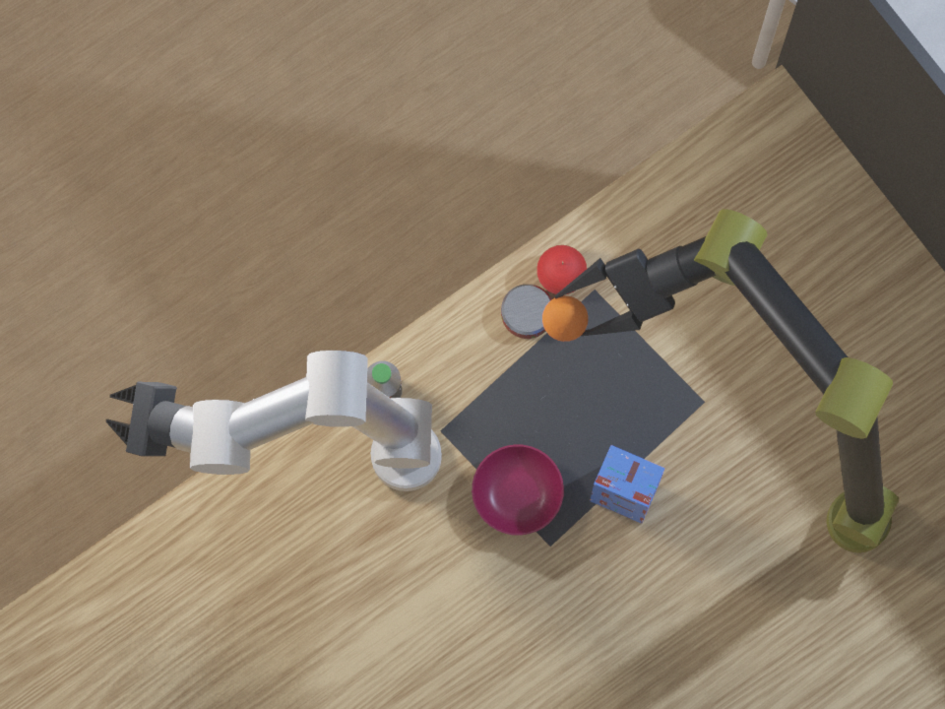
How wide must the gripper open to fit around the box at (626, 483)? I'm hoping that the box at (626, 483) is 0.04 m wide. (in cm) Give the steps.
Depth ≈ 413.6 cm
Edge pixels: (599, 472), (654, 496)
Size in the image = √((654 - 599)² + (496 - 472)²) = 60 px
Focal length ≈ 2680 px
True size = depth · size in the image / focal length = 413.6 · 60 / 2680 = 9.3 cm
